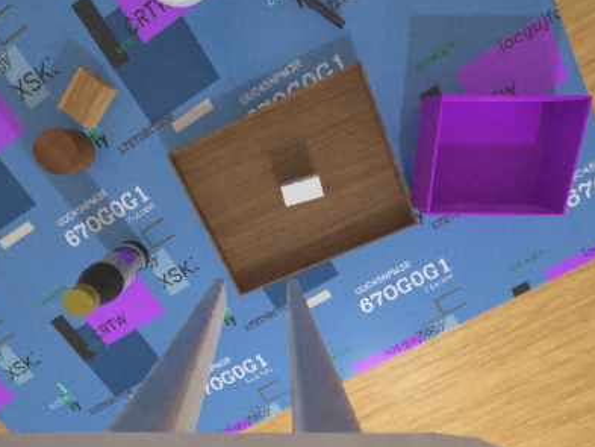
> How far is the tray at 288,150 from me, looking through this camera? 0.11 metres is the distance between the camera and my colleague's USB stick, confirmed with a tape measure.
around 0.433 metres
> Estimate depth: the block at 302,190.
around 0.419 metres
